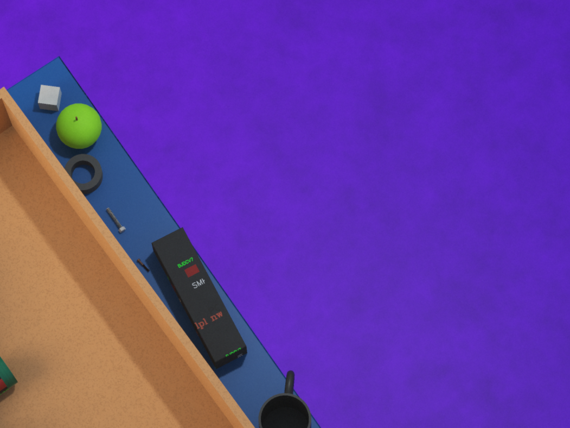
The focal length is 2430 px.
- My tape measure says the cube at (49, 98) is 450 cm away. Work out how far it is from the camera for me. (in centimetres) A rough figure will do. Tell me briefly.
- The depth of the cube at (49, 98) is 450 cm.
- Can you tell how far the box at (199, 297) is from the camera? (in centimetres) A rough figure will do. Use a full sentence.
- The distance from the camera to the box at (199, 297) is 437 cm.
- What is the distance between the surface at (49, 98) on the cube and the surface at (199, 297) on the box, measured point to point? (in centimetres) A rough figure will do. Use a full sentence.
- Going straight from the surface at (49, 98) on the cube to the surface at (199, 297) on the box covers 48 cm.
